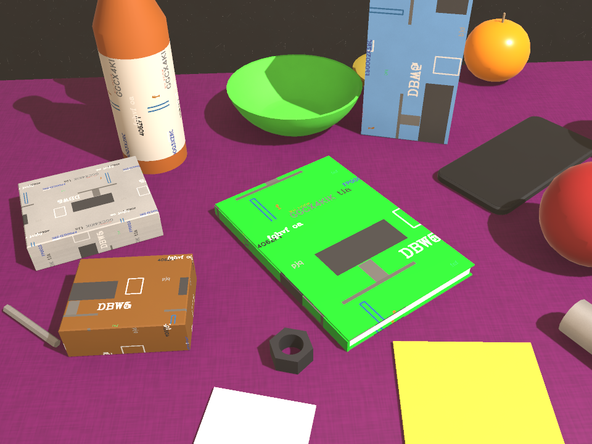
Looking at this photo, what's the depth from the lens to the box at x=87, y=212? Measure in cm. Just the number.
48.3
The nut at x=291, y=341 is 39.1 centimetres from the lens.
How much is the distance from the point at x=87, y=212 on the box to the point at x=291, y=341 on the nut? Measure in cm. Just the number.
19.3
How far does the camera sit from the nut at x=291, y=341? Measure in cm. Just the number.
39.1
